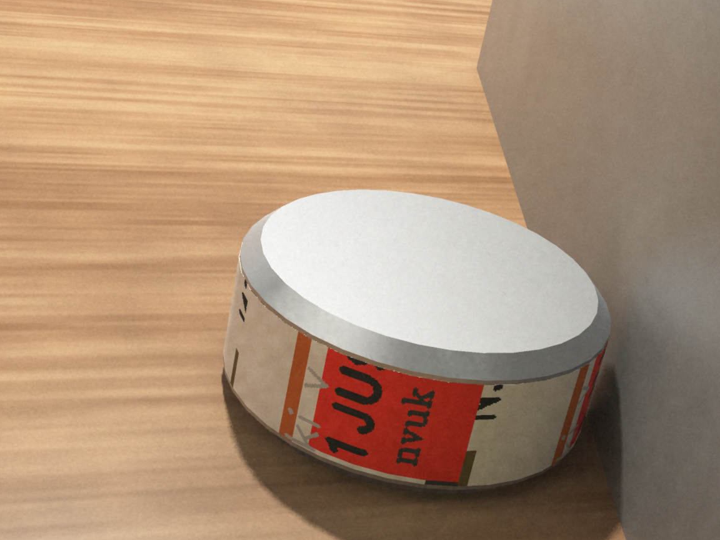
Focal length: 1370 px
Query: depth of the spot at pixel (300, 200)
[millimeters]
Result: Around 326mm.
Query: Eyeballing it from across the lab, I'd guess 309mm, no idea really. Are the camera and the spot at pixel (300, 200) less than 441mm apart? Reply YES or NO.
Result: YES.
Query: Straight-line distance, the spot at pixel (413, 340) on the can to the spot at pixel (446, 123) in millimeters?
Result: approx 234mm
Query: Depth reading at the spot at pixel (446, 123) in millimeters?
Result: About 499mm from the camera.
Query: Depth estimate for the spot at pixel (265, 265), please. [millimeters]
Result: Approximately 294mm.
